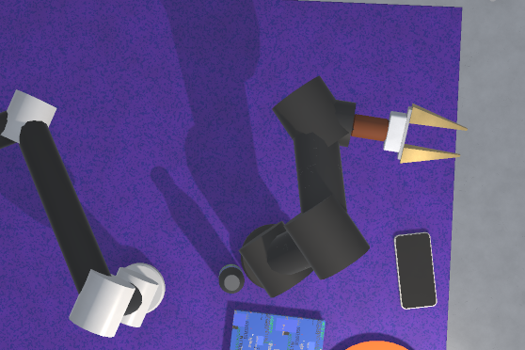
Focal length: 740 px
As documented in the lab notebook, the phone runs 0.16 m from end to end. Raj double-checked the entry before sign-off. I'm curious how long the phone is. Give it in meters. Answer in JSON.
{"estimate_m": 0.16}
